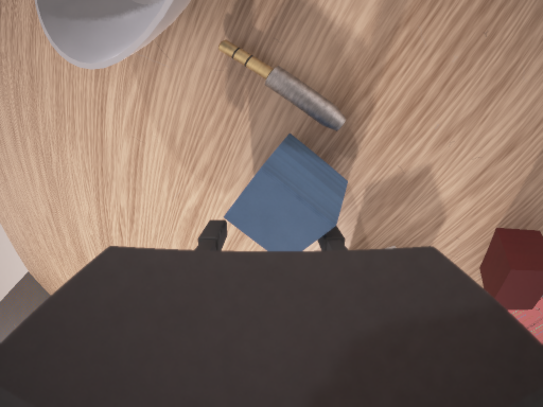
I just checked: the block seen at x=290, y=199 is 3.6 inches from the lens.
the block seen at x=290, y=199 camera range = 3.6 inches.
